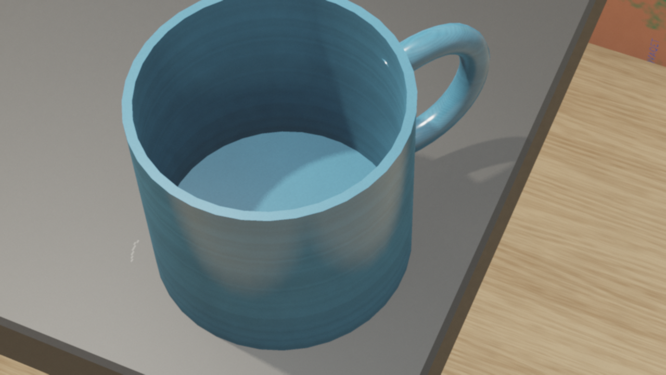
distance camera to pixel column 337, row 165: 0.509 metres
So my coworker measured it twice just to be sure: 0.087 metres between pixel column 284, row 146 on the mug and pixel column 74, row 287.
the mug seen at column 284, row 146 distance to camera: 0.512 metres
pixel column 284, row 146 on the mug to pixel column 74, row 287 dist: 0.087 metres
